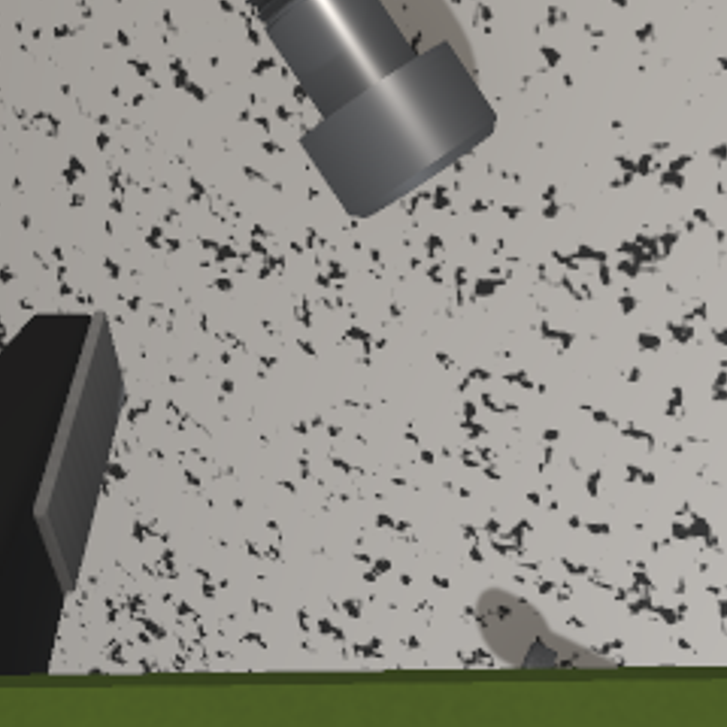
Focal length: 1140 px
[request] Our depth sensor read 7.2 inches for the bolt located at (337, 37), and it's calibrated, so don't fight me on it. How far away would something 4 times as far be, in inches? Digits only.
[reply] 28.8
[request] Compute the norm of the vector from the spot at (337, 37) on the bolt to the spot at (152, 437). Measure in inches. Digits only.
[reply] 4.6
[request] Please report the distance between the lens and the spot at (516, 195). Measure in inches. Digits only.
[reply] 8.2
